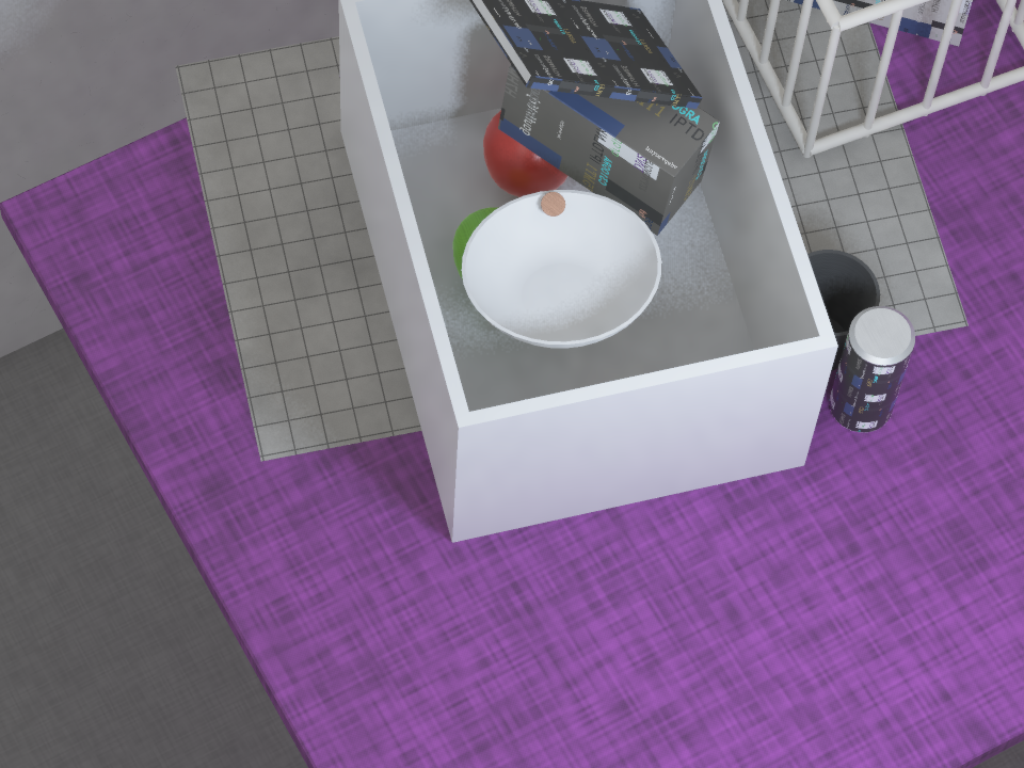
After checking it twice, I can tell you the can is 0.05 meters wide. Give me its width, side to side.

0.05 meters.

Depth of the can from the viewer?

2.54 meters.

